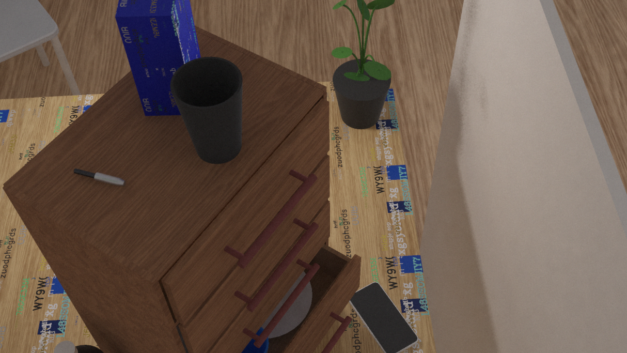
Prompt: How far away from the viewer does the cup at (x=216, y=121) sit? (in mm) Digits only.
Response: 833

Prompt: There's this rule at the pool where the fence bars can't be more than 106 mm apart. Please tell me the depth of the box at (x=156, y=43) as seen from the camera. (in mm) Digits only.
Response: 858

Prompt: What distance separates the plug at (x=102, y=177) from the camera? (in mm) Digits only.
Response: 888

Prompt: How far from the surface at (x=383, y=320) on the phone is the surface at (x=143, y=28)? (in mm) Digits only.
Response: 787

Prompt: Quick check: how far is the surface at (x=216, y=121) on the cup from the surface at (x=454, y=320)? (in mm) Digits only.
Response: 1287

